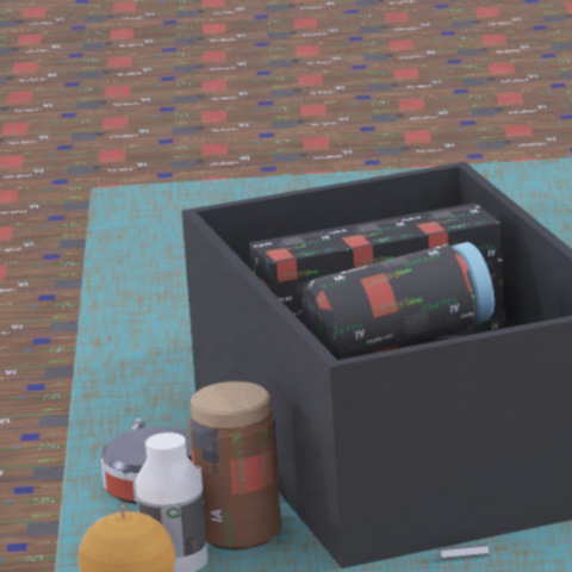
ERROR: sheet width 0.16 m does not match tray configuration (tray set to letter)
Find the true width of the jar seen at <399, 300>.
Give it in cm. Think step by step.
Depth ≈ 269.2 cm
Endpoints: (387, 261), (409, 345)
Size in the image = √((409 - 387)² + (345 - 261)²) = 87 px
Focal length ≈ 3370 px
Physical size = depth · size in the image / focal length = 269.2 · 87 / 3370 = 6.9 cm
